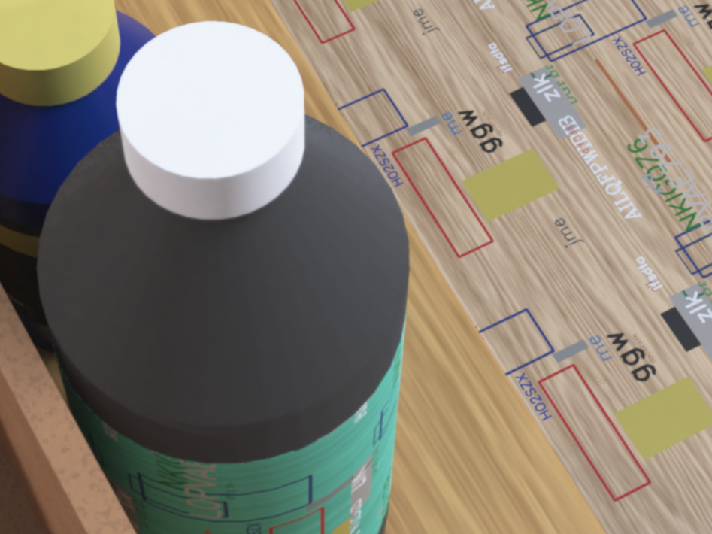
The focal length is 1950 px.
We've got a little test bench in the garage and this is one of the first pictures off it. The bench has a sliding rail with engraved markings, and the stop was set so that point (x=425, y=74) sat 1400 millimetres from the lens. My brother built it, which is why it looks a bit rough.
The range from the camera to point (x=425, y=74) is 1400 millimetres.
